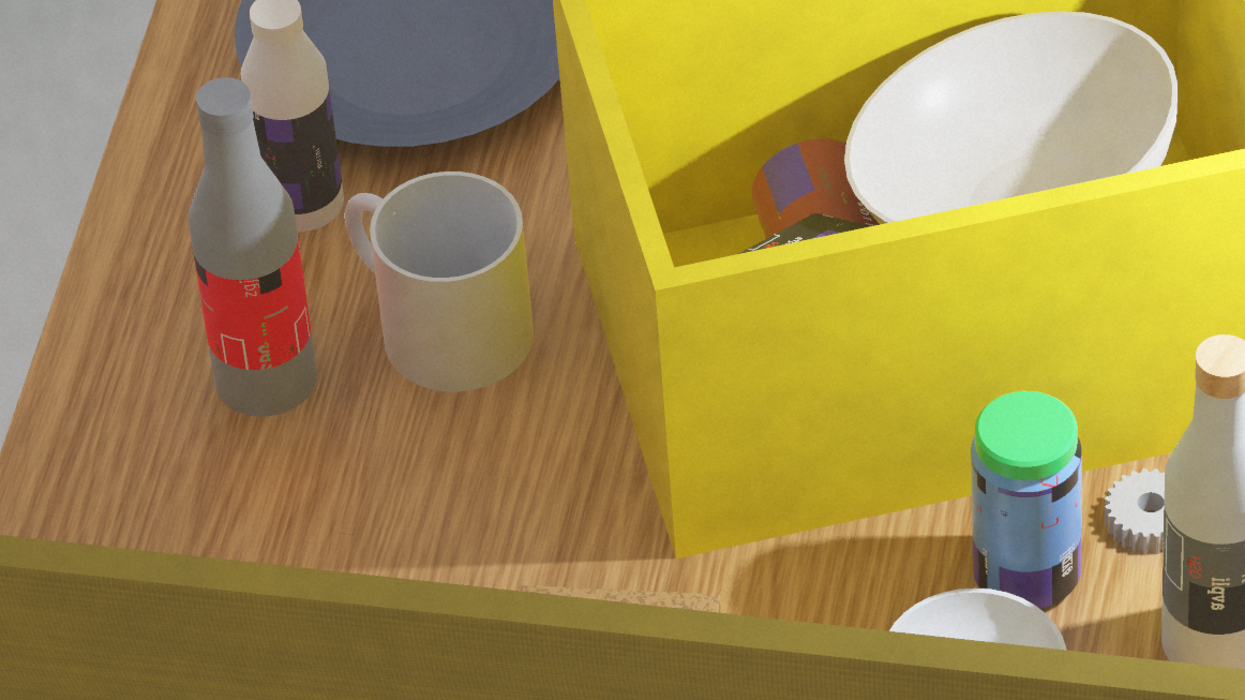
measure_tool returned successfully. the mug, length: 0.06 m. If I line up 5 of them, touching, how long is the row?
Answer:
0.3 m.
